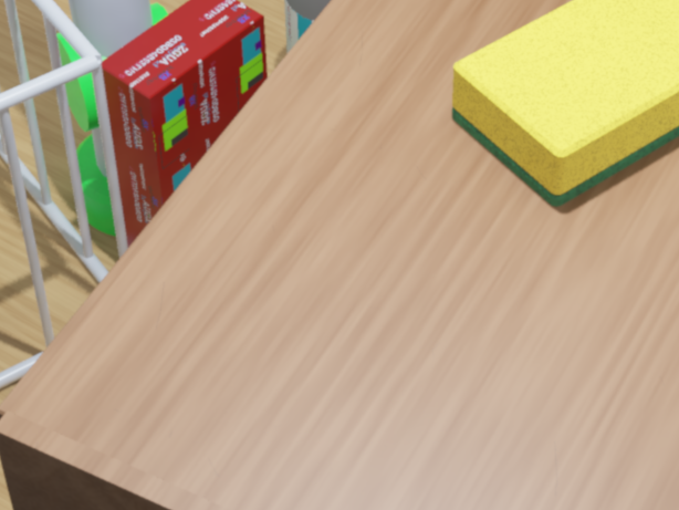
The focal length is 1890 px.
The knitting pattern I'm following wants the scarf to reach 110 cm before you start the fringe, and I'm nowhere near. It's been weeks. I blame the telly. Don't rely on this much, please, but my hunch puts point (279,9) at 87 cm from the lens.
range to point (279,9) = 132 cm
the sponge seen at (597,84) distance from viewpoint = 76.6 cm
